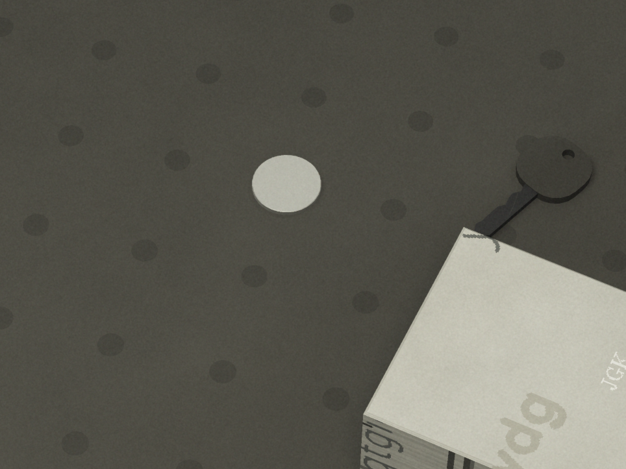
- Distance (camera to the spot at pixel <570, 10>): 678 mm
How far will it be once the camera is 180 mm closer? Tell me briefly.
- That comes to 498 mm.
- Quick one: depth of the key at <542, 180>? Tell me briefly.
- The depth is 647 mm.
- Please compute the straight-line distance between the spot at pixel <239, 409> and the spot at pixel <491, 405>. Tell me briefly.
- 78 mm
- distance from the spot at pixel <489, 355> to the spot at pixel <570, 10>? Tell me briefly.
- Straight line: 142 mm.
